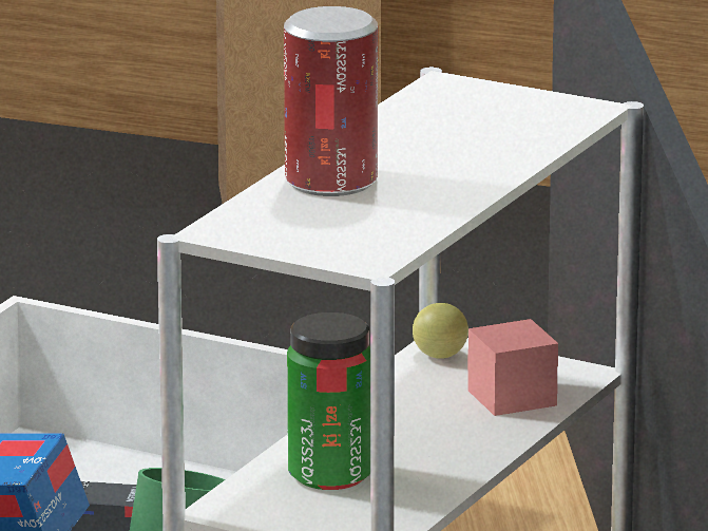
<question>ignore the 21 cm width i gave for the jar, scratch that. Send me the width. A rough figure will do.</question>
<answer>6 cm wide.</answer>
